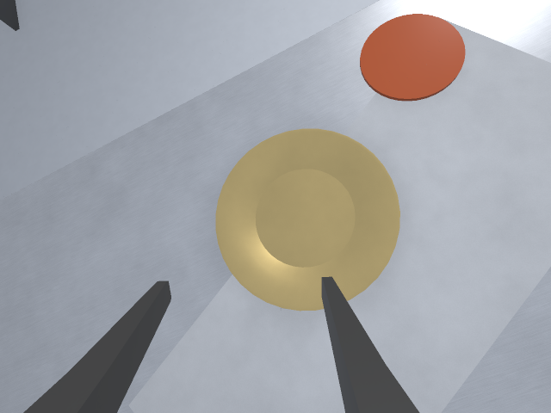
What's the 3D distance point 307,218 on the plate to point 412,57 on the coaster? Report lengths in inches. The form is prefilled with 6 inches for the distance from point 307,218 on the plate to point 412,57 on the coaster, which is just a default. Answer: 8 inches
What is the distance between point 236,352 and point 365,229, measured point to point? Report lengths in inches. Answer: 7 inches
